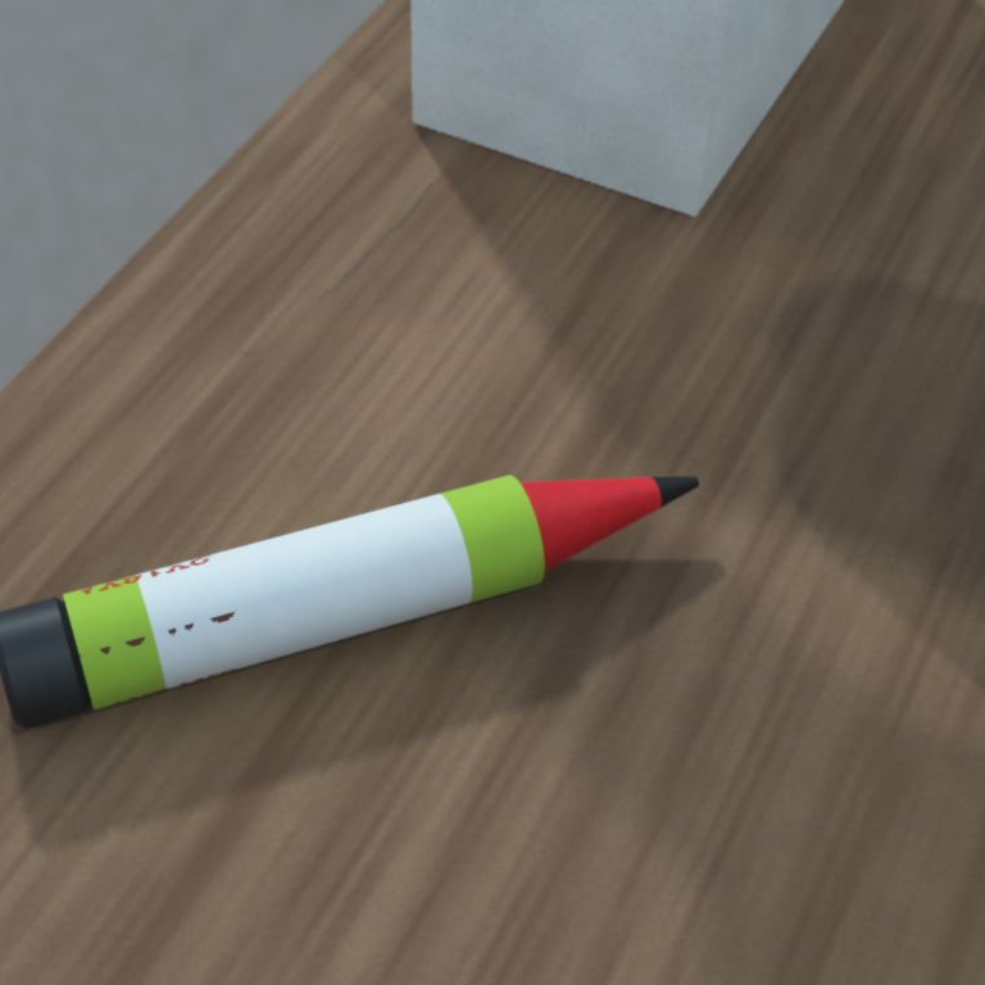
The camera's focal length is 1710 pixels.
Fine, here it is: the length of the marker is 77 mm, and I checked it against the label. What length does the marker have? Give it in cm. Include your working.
Real span ≈ 7.7 cm (from the question)
No estimate is needed, so the answer is 7.7 cm.
